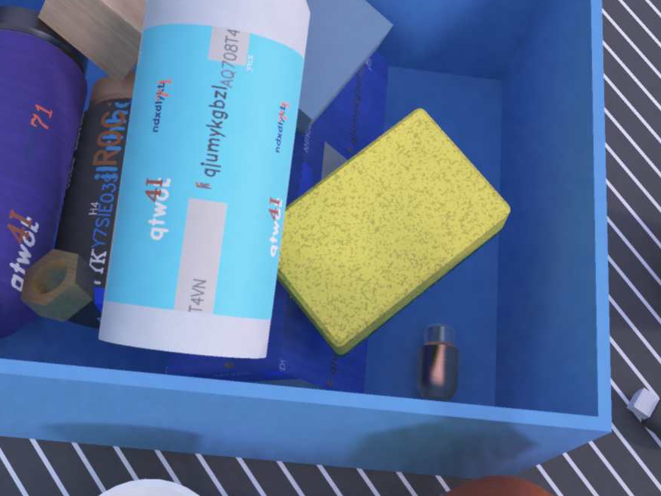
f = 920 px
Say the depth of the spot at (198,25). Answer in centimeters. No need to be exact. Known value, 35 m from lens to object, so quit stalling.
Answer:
Roughly 35 centimeters. The 35 m figure must have the wrong number or unit.
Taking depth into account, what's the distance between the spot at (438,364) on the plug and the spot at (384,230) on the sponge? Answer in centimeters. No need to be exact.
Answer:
around 12 centimeters
